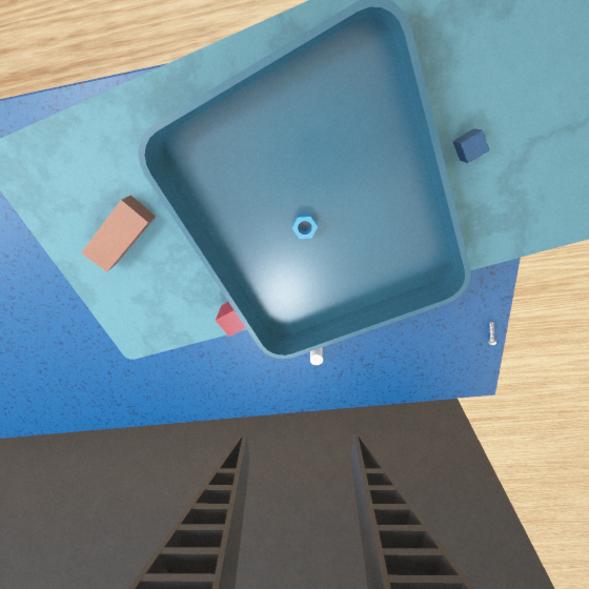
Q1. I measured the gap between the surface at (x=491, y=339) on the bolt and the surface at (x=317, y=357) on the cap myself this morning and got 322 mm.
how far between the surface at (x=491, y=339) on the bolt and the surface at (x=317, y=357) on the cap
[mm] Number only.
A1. 322

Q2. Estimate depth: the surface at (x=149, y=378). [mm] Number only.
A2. 698

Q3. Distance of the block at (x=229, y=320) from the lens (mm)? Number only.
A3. 555

